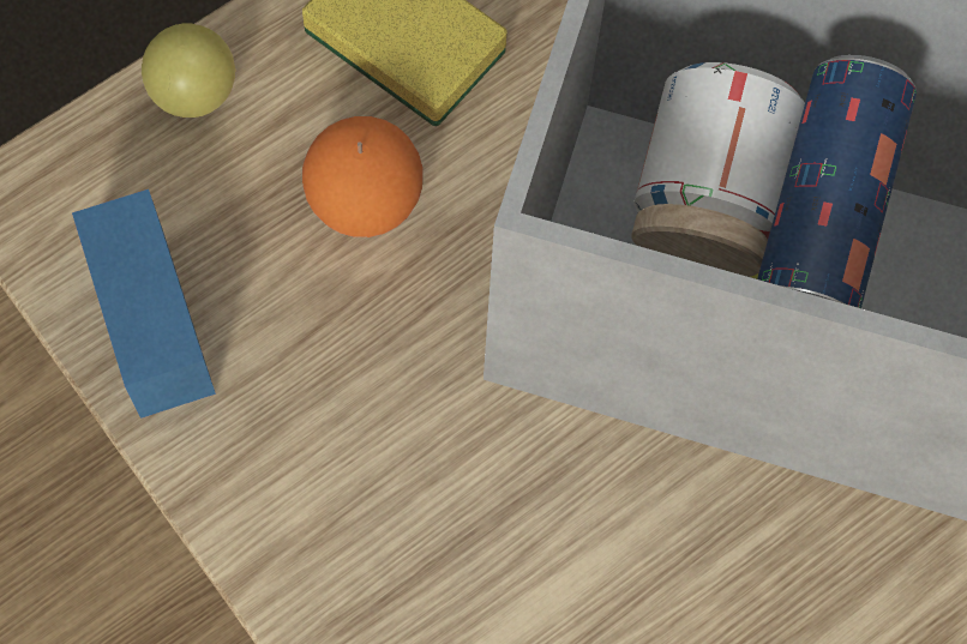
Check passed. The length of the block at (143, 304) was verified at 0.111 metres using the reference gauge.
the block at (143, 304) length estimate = 0.111 metres
